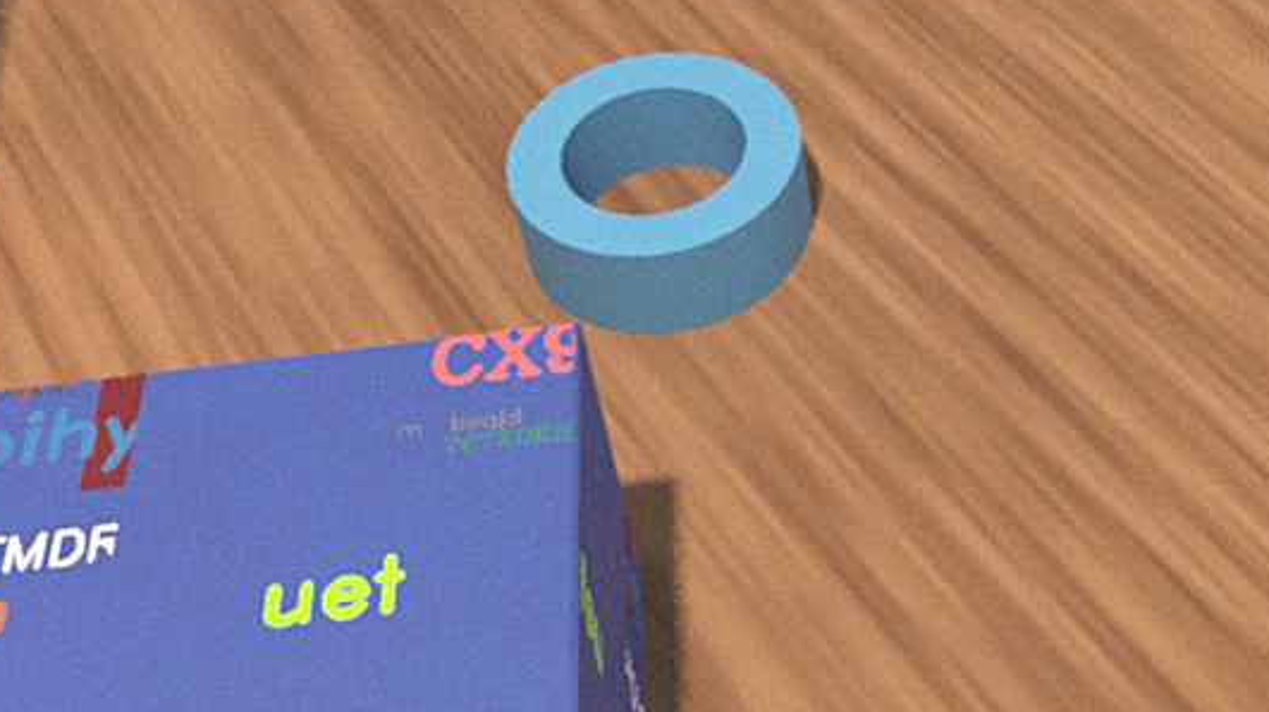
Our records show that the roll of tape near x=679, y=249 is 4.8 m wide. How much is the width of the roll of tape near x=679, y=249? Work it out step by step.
4.8 m can't be right, so I'll go by the picture.
Depth ~ 35.7 cm
Opposite edges: (521, 229), (802, 159)
Size in pixels = sqrt((802 - 521)**2 + (229 - 159)**2) = 290 px
Focal length ~ 2150 px
Actual size = depth * size in pixels / focal length = 35.7 * 290 / 2150 = 4.8 cm
